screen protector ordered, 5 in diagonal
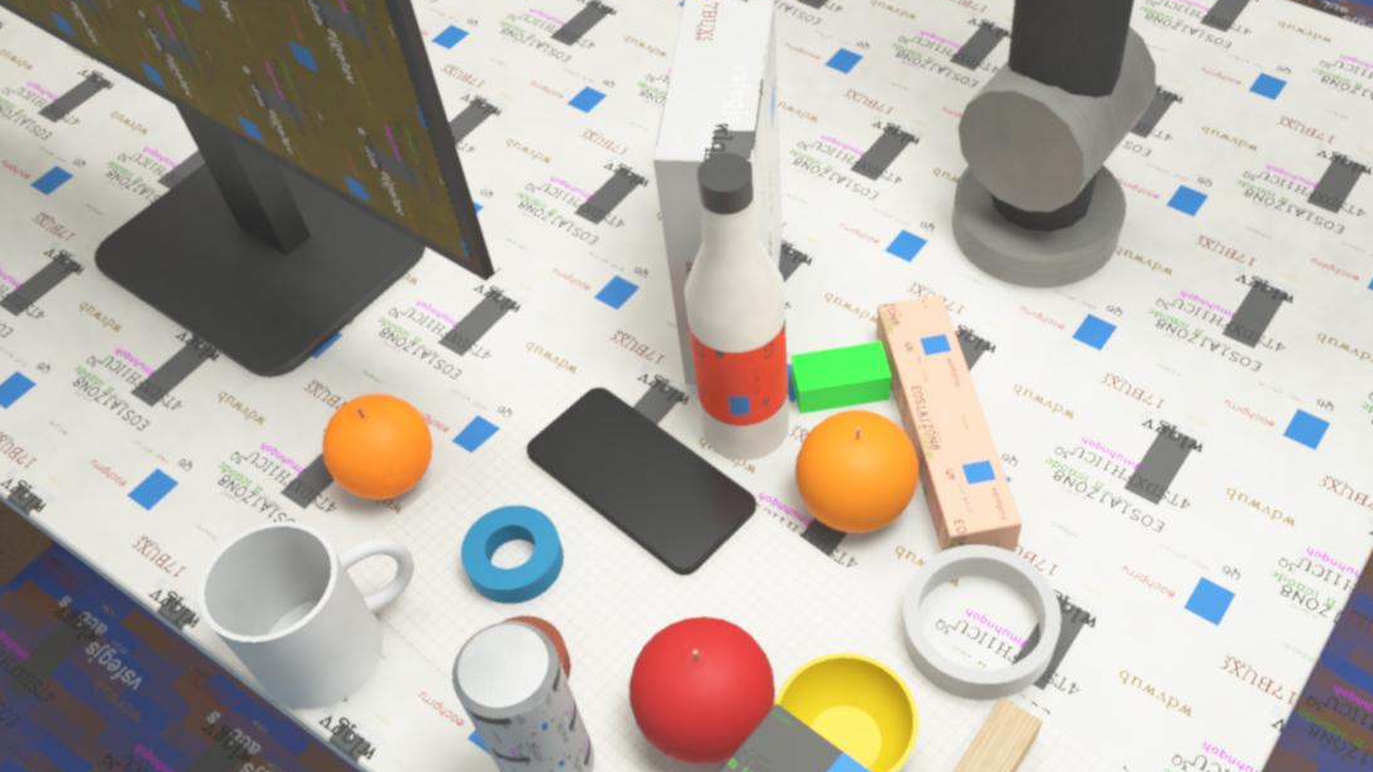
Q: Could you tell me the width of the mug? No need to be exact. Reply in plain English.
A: Probably around 4 in.
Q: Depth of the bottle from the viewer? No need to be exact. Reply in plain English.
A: 29 in.
